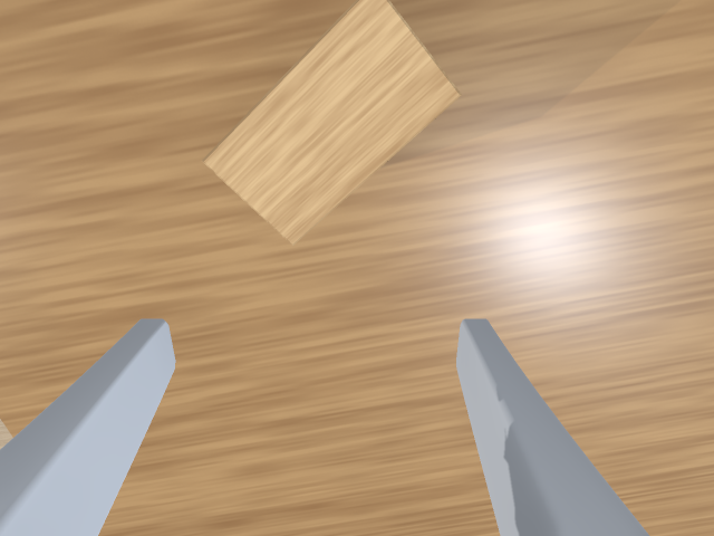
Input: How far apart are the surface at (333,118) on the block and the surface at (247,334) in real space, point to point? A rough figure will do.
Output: 16 cm
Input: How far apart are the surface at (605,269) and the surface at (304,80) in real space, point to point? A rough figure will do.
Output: 21 cm
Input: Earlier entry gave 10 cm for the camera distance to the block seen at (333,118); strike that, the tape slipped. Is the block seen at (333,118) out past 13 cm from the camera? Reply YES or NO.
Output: YES
